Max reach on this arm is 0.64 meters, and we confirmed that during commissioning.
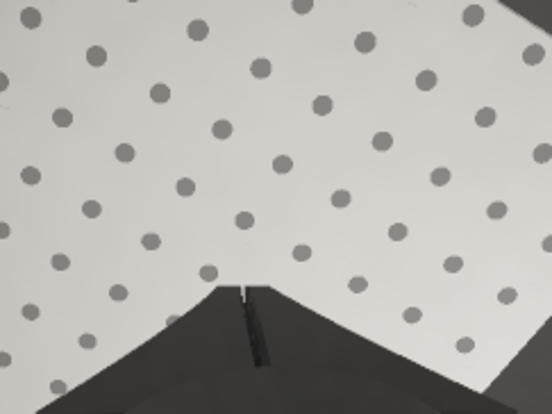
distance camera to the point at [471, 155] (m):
0.48
